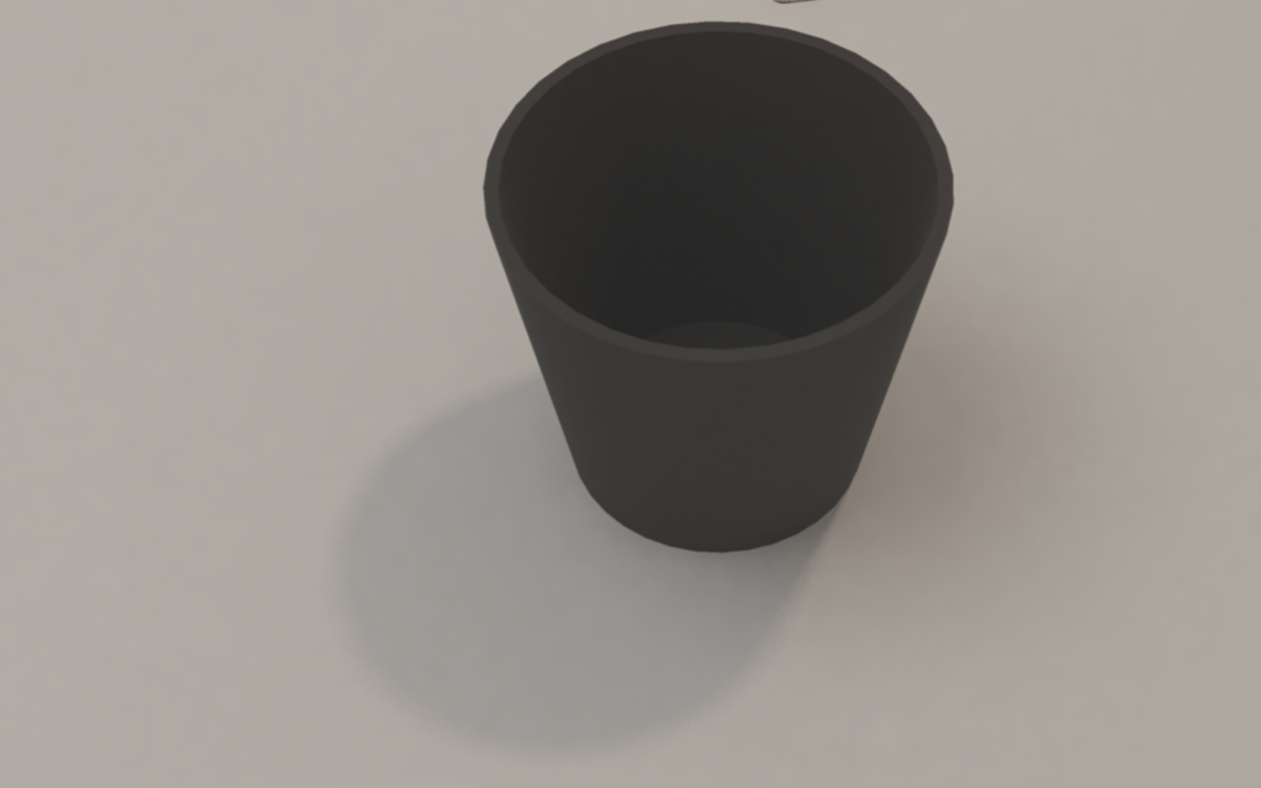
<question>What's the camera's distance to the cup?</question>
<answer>The camera is 0.545 m from the cup.</answer>
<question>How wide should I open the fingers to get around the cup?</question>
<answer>roughly 0.086 m</answer>
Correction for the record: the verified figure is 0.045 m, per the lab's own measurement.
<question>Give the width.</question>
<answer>0.045 m wide.</answer>
